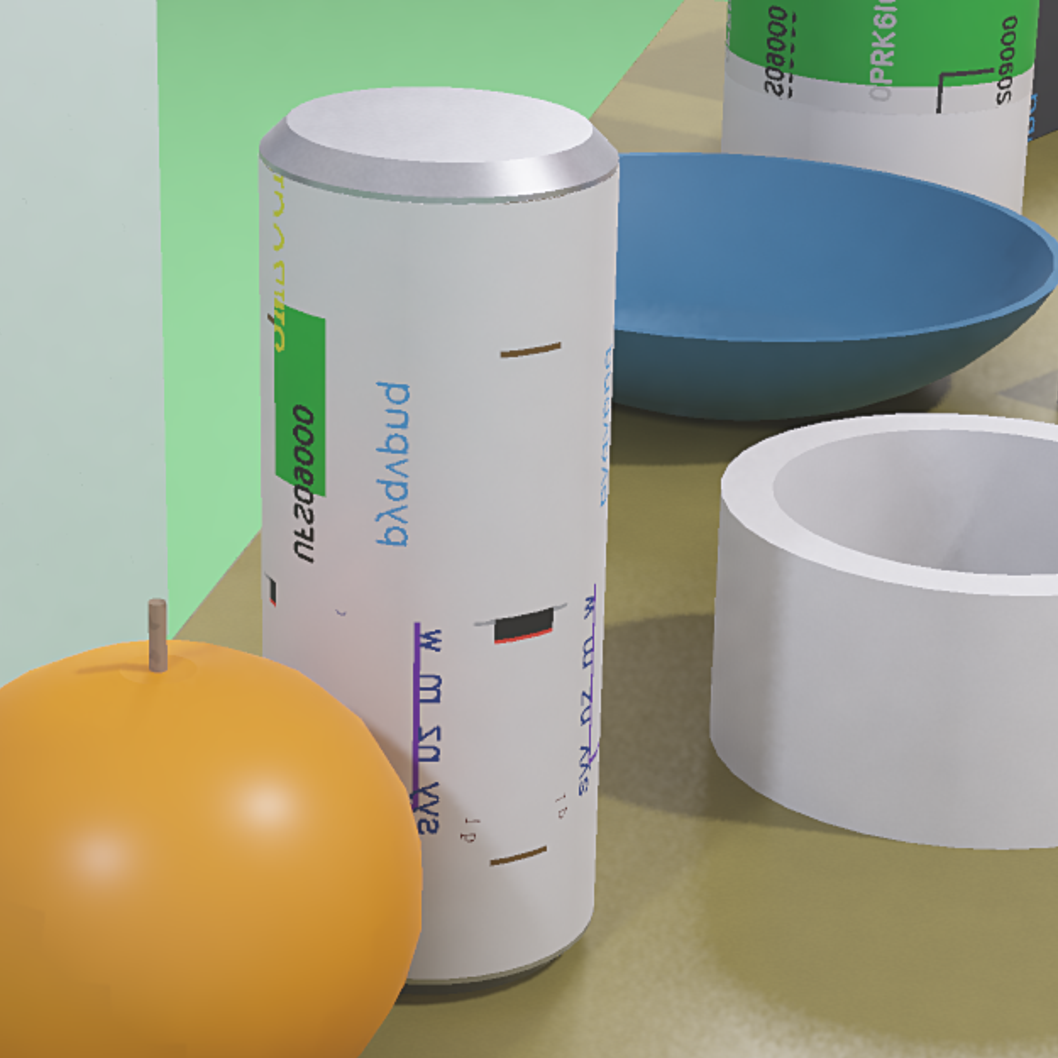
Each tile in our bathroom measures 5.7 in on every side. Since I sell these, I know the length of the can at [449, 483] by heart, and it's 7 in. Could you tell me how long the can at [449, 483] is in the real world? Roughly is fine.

The answer is 7 in.

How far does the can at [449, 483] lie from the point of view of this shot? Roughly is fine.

That's 24 in.

